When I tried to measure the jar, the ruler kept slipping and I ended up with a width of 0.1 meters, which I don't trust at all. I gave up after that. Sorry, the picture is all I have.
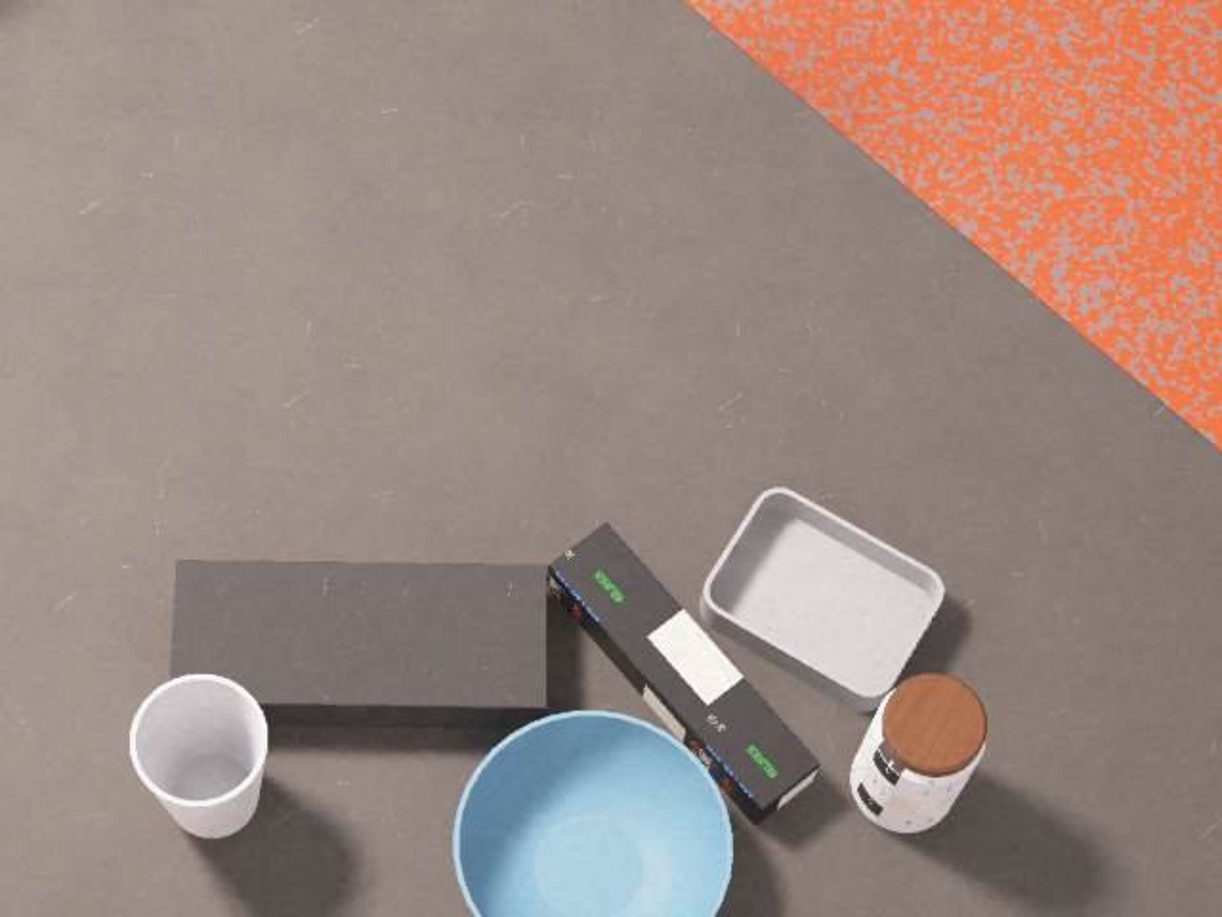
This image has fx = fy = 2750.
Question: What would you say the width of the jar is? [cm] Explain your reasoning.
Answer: Depth ≈ 154.1 cm
Edge pixels: (869, 728), (966, 776)
Apparent size = √((966 − 869)² + (776 − 728)²) = 108 px
Actual size = depth × apparent size / focal length = 154.1 × 108 / 2750 = 6.1 cm
